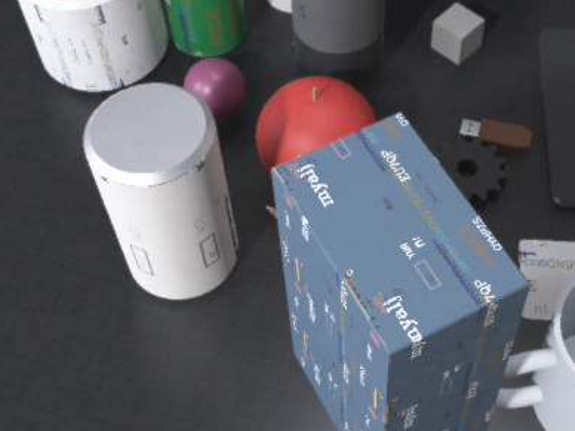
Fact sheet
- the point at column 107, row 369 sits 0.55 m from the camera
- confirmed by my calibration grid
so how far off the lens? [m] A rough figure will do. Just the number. 0.55
